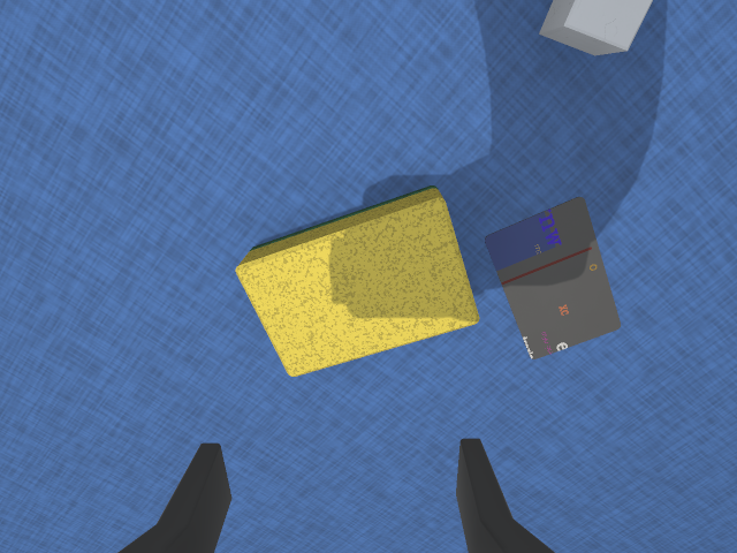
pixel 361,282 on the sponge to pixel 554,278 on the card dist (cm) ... 11
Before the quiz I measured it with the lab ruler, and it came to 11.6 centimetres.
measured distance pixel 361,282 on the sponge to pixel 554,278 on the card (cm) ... 11.6
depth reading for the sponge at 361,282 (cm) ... 22.6
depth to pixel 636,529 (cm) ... 33.8
